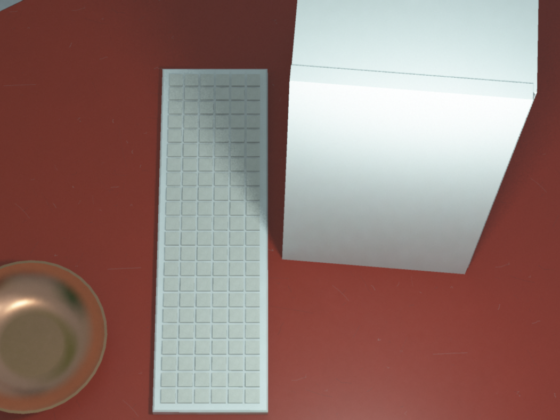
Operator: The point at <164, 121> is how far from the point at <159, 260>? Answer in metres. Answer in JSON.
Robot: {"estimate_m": 0.18}
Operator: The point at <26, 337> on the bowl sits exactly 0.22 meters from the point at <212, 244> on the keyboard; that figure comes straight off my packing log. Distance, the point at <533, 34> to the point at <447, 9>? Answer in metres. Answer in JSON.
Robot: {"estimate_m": 0.07}
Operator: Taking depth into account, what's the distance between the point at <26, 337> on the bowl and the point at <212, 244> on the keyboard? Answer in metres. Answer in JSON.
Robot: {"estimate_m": 0.22}
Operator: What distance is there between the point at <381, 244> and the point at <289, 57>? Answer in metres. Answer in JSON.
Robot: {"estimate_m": 0.28}
